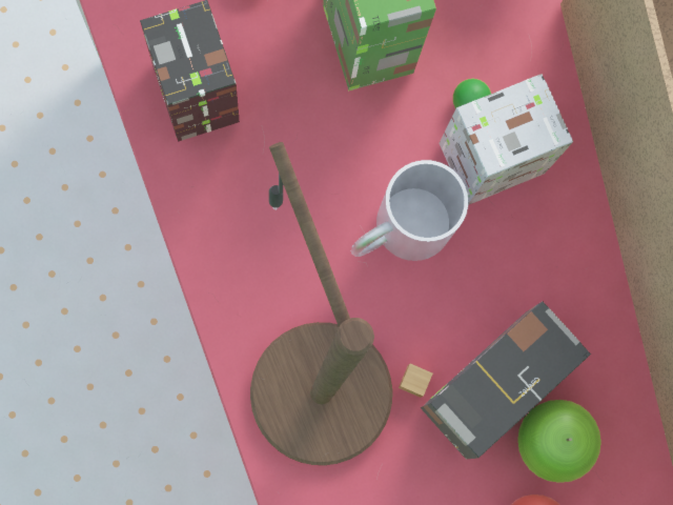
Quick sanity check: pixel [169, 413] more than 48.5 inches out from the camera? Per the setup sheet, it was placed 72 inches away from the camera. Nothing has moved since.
yep
